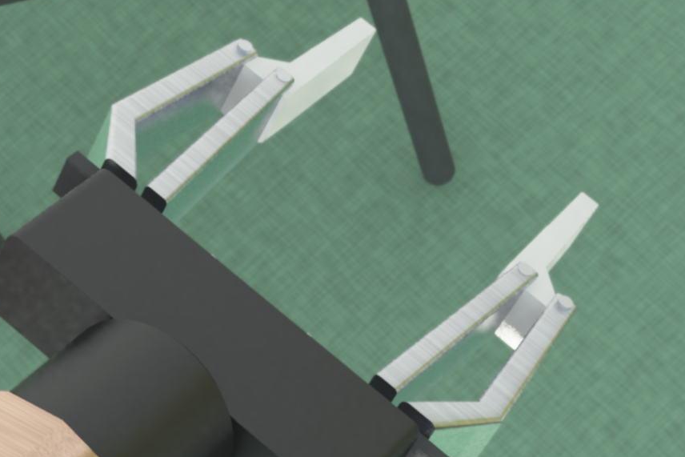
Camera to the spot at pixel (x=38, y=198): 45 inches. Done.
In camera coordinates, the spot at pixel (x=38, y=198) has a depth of 45 inches.
